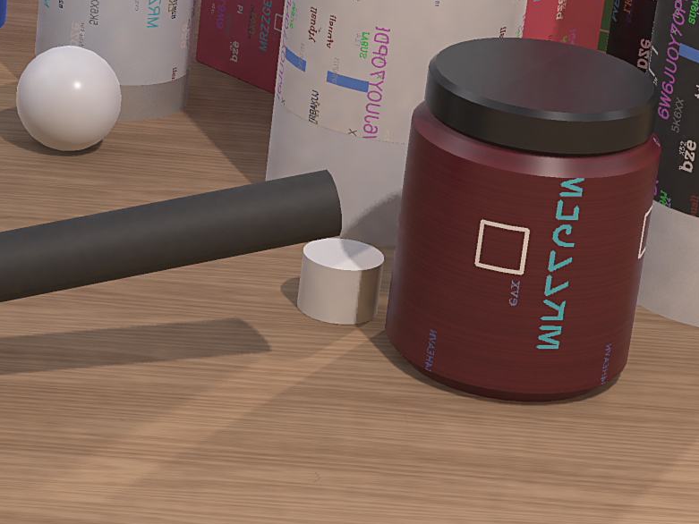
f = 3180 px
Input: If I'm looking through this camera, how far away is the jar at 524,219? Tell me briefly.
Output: Approximately 101.4 centimetres.
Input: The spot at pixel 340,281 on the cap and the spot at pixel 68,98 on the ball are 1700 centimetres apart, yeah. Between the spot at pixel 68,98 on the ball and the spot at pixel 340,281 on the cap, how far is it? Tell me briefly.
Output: That 1700 centimetres doesn't fit this picture. I'd estimate 16.1 centimetres.
